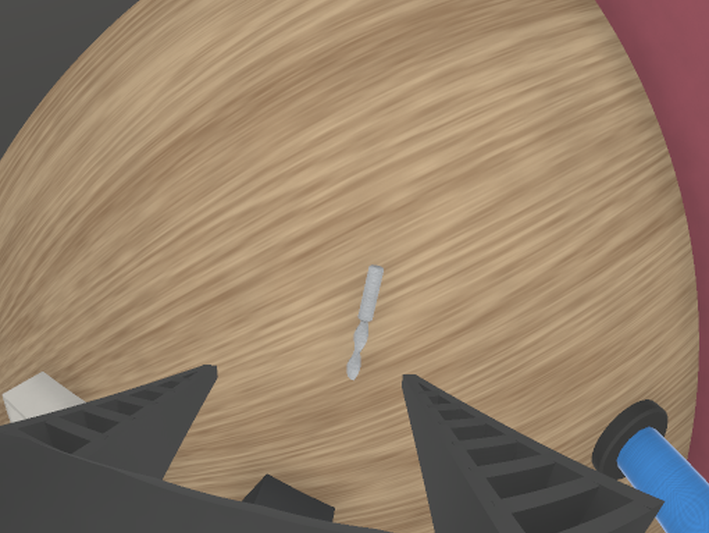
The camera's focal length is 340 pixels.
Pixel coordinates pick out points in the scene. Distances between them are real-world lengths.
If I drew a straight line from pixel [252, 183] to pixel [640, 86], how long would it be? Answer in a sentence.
From pixel [252, 183] to pixel [640, 86] it is 0.314 m.
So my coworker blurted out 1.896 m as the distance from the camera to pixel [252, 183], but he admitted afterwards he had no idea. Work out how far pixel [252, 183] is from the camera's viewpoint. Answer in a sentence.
Pixel [252, 183] has a depth from the camera of 0.213 m.
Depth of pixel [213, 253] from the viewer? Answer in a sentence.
Measured from the camera, pixel [213, 253] is 0.225 m away.
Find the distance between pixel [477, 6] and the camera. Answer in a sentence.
The range from the camera to pixel [477, 6] is 0.177 m.
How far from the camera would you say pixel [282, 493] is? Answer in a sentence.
Pixel [282, 493] sits 0.251 m from the camera.
